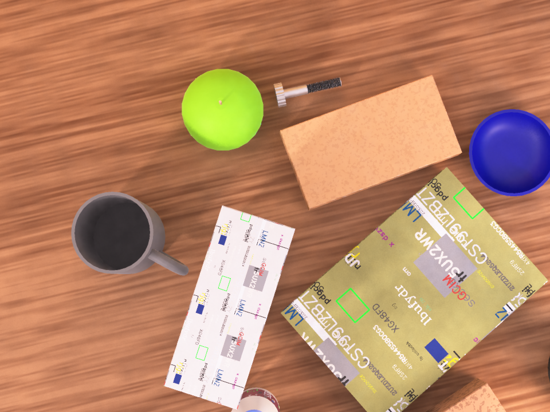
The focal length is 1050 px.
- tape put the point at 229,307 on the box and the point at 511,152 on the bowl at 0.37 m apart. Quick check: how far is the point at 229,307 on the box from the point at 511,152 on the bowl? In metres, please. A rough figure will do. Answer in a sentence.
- A straight line from the point at 229,307 on the box to the point at 511,152 on the bowl would be 0.37 m long.
